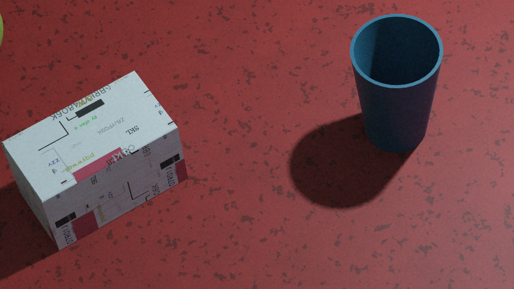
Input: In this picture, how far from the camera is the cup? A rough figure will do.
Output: 1.3 metres.
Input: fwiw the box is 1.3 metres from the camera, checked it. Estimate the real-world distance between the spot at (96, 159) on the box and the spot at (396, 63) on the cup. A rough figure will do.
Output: 0.3 metres.
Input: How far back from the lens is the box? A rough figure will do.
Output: 1.3 metres.
